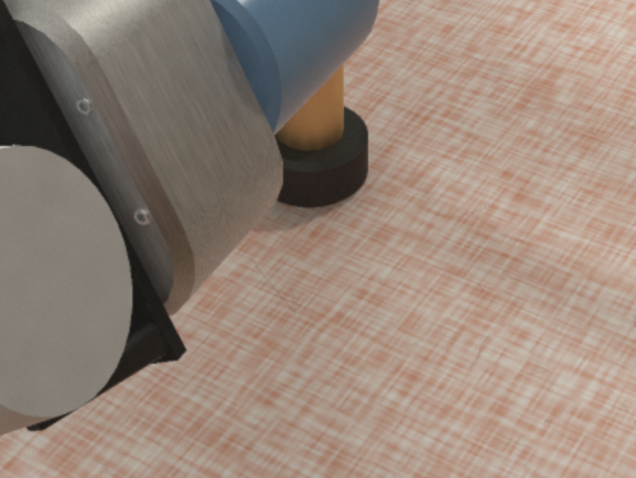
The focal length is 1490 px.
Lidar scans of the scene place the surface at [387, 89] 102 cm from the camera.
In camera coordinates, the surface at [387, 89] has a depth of 102 cm.
